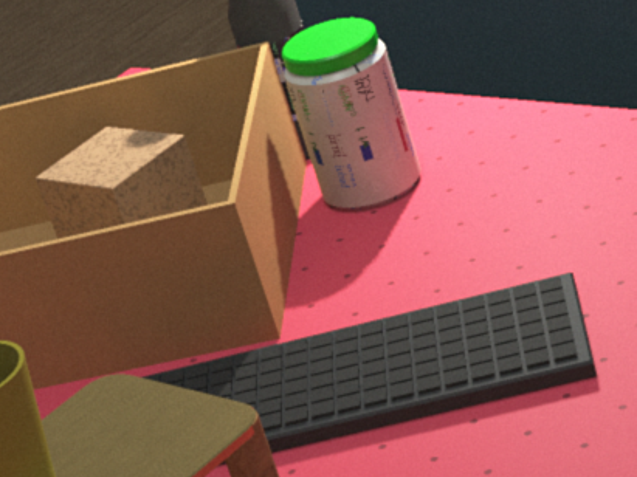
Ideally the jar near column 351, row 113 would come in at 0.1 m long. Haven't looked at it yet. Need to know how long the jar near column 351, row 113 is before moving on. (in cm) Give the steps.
Depth: about 184.0 cm
Edge pixels: (322, 23), (380, 205)
Apparent size = sqrt((380 - 322)^2 + (205 - 23)^2) = 191 px
Focal length: about 2240 px
Real size = depth * apparent size / focal length = 184.0 * 191 / 2240 = 15.7 cm
